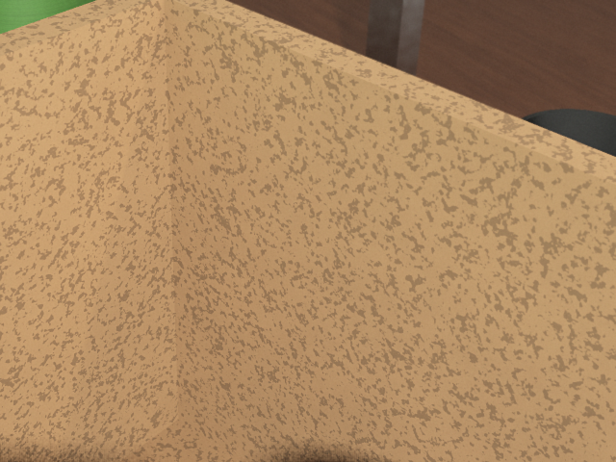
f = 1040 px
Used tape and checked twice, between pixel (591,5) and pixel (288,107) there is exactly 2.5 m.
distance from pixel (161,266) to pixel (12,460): 0.1 m.
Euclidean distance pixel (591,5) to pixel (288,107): 2.5 m.
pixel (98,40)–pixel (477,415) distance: 0.19 m.
